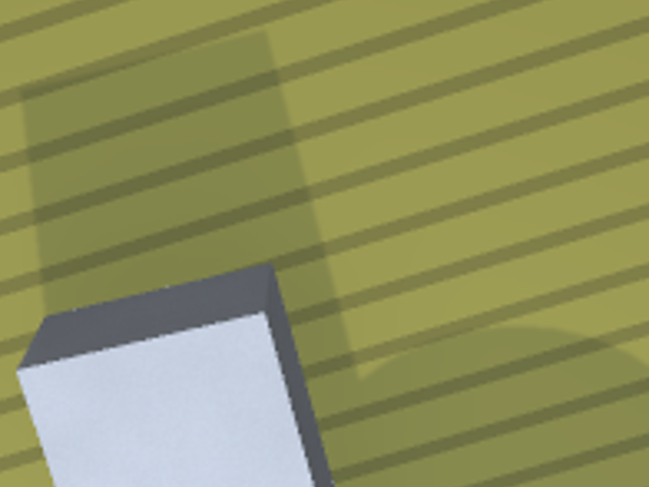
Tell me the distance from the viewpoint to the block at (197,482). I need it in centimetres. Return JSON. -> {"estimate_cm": 30}
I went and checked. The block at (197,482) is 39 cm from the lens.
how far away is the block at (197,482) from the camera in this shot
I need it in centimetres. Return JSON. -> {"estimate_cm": 39}
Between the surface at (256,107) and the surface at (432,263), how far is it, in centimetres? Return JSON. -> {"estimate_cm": 6}
